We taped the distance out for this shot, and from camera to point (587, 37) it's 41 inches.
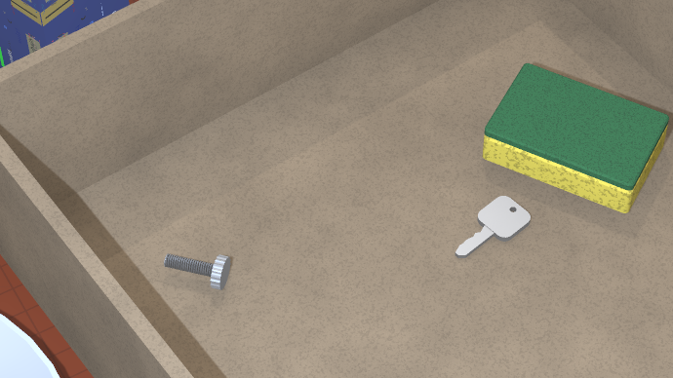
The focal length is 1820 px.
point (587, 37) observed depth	41 inches.
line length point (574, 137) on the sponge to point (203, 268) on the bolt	8.2 inches.
